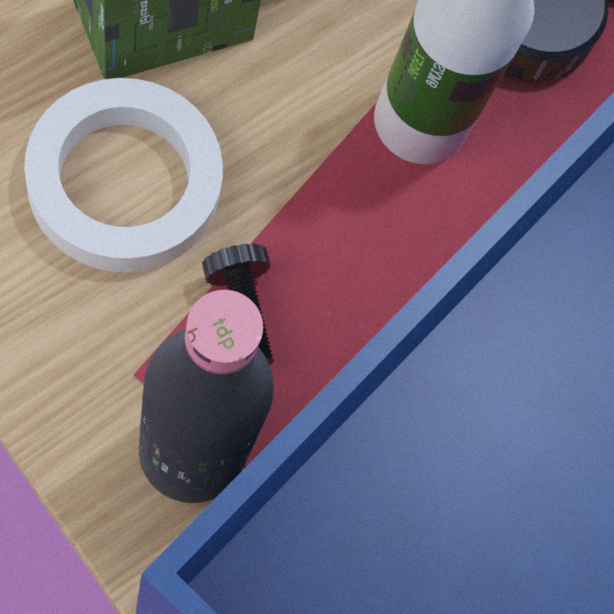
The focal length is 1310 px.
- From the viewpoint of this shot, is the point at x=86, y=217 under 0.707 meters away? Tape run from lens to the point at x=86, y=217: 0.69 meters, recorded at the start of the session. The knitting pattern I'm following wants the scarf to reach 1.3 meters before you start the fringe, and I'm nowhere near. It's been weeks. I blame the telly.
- yep
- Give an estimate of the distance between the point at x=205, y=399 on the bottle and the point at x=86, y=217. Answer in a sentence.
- It comes to 0.203 meters.
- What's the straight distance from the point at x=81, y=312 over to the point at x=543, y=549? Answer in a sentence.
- It comes to 0.273 meters.
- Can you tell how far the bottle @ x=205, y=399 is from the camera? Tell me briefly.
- Depth: 0.521 meters.
